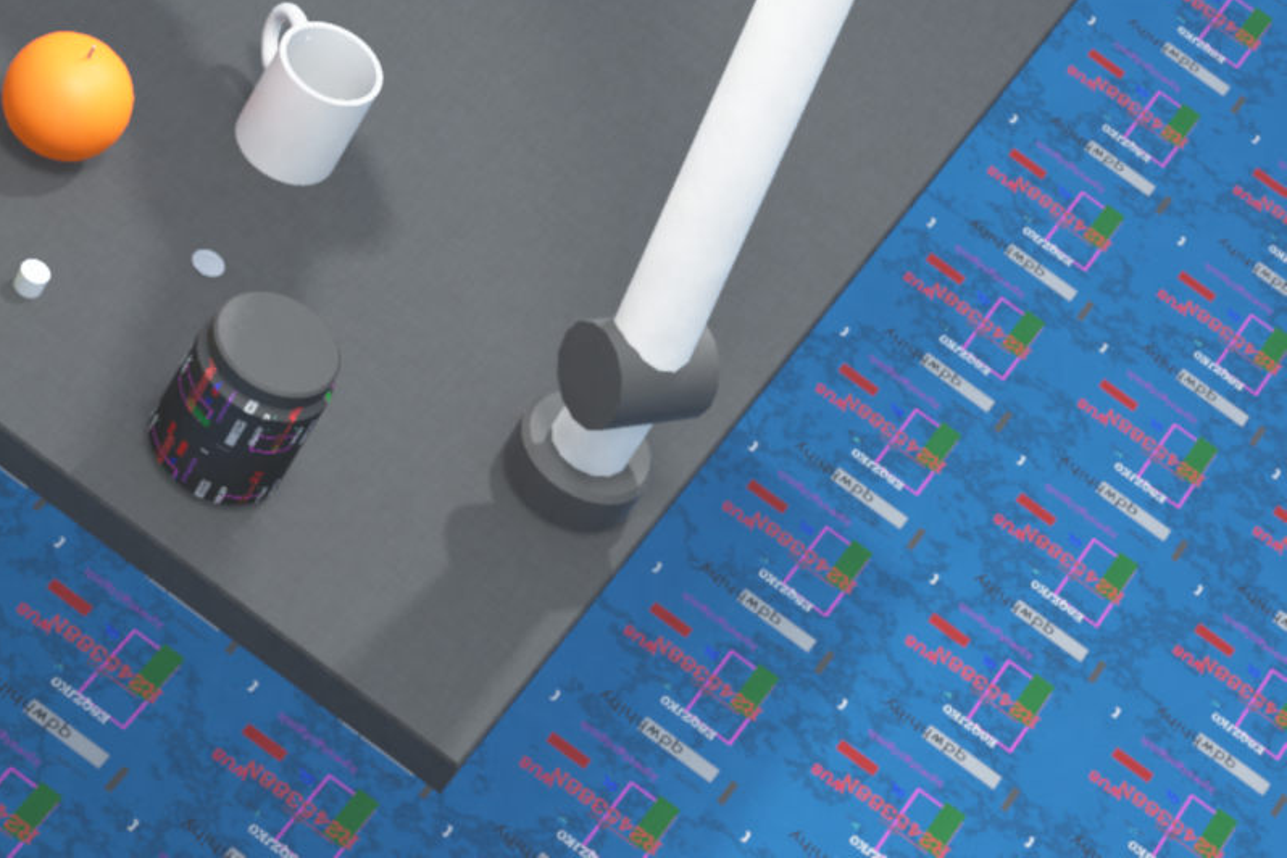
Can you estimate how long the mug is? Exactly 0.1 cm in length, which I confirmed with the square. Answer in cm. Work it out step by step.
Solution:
0.1 cm can't be right, so I'll go by the picture.
Distance from the camera ~ 377.5 cm
Endpoints: (264, 171), (336, 27)
Apparent span = sqrt((336 - 264)**2 + (171 - 27)**2) = 161 px
Focal length ~ 6080 px
Physical span = distance from the camera * apparent span / focal length = 377.5 * 161 / 6080 = 10.0 cm
